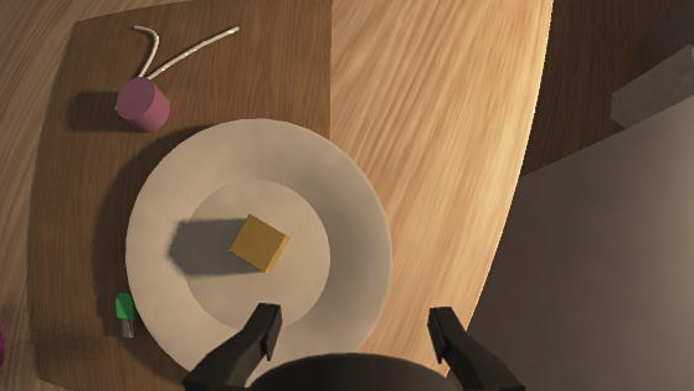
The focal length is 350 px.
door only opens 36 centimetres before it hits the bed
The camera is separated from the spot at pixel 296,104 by 27 centimetres.
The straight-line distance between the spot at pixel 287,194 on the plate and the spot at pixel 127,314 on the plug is 16 centimetres.
